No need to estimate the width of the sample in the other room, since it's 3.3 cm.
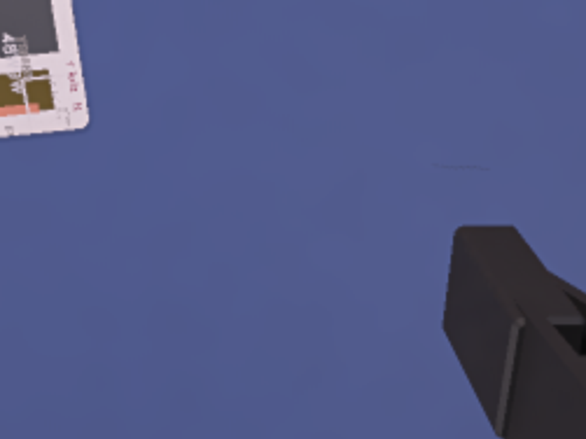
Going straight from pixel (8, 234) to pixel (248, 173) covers 8.2 cm.
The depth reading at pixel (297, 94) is 30.8 cm.
